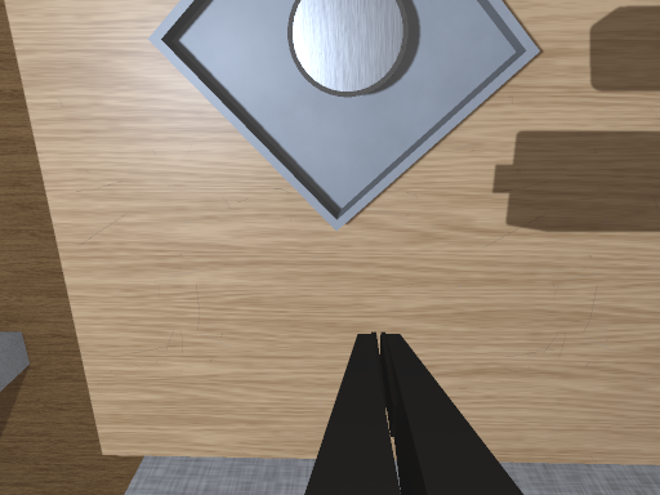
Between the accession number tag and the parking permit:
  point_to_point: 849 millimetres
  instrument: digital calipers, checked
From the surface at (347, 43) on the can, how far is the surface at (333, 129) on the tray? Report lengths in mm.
approx. 73 millimetres
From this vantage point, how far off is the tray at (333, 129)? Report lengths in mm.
approx. 396 millimetres
